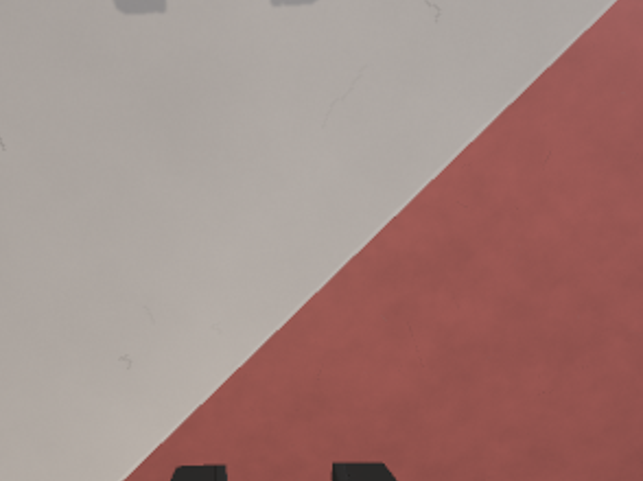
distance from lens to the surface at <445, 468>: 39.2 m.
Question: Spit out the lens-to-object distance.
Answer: 39.2 m can't be right. It looks like about 39.2 in.

